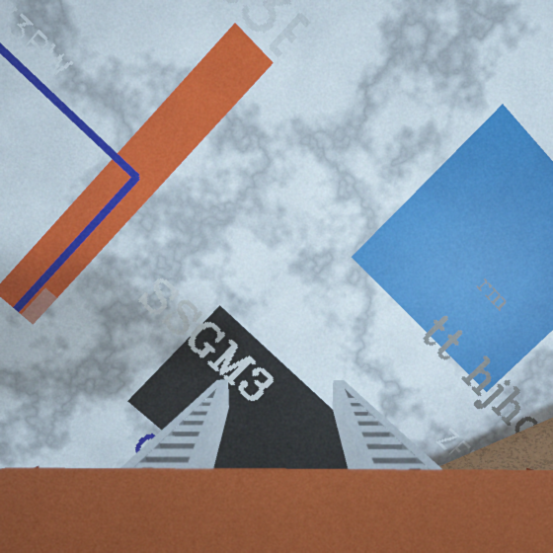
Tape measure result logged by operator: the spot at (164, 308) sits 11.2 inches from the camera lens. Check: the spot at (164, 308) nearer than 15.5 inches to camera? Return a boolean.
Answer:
True
